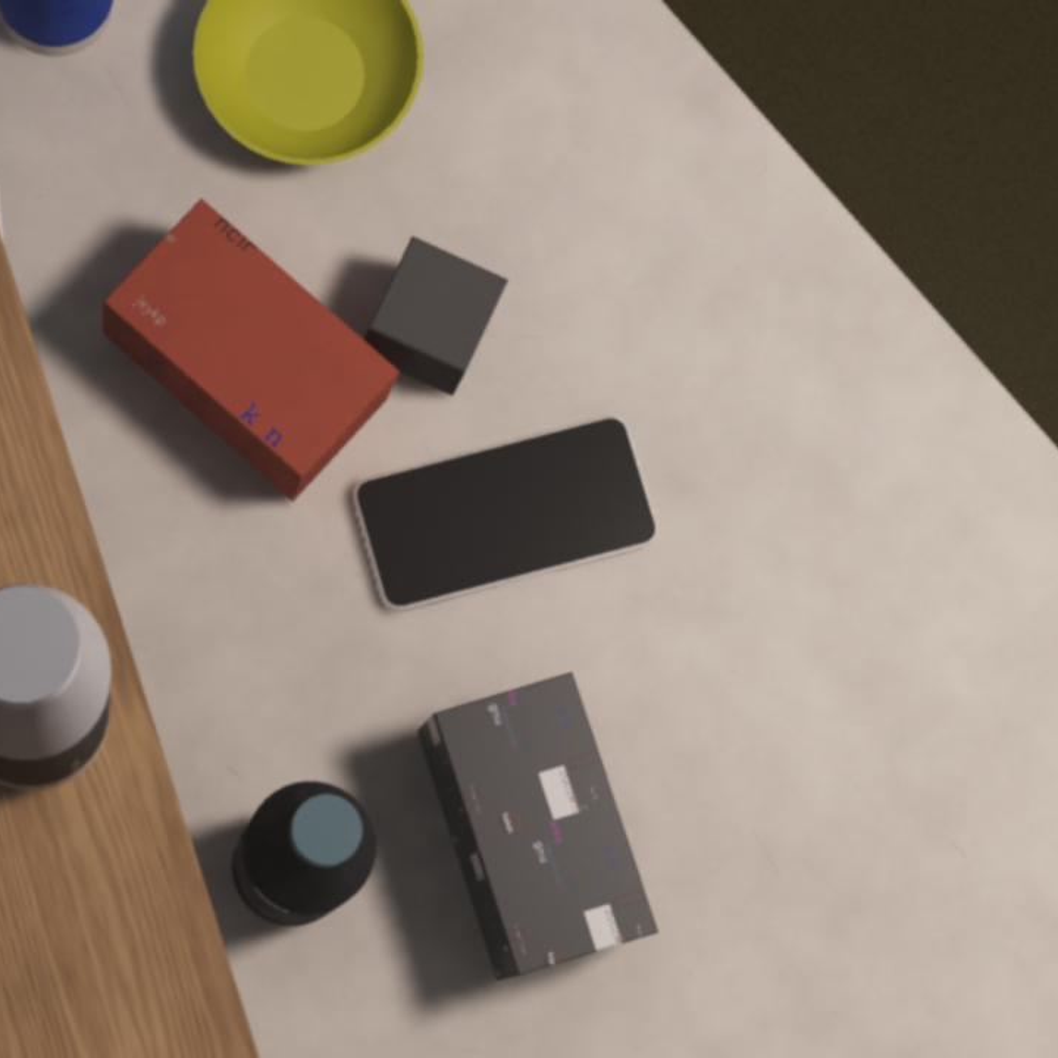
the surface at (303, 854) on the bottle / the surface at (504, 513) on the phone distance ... 0.32m.
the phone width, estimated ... 0.07m.
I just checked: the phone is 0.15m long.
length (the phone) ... 0.15m.
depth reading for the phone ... 1.5m.
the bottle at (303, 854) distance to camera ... 1.25m.
